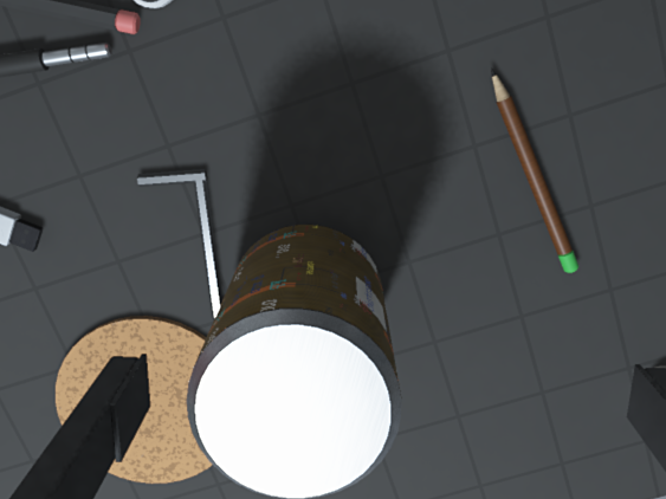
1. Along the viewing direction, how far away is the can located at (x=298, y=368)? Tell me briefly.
22.1 centimeters.
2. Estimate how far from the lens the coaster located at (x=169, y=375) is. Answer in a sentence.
It's 34.2 centimeters away.
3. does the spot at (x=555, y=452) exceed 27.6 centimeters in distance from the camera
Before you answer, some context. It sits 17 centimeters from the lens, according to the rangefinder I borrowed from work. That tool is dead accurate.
no
